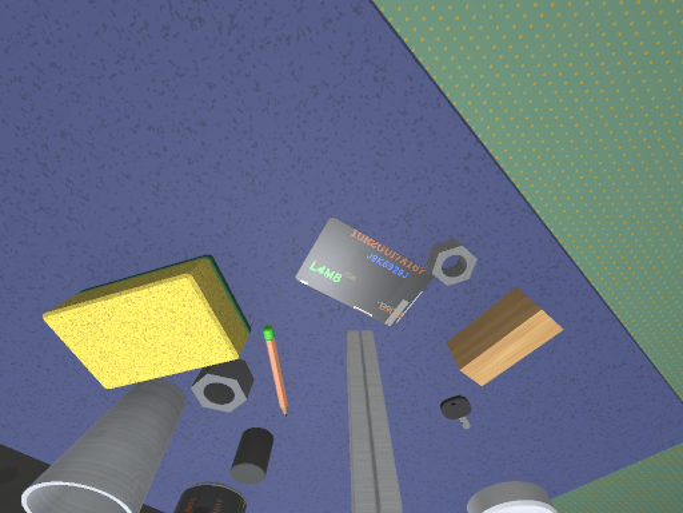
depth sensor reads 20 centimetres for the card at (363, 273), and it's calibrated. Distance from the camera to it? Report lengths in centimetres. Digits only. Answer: 20
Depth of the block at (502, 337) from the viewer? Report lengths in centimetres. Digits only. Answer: 18.9
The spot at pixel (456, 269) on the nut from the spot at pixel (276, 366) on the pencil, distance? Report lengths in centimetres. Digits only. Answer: 16.2
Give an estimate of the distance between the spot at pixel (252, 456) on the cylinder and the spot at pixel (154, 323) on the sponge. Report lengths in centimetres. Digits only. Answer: 15.5
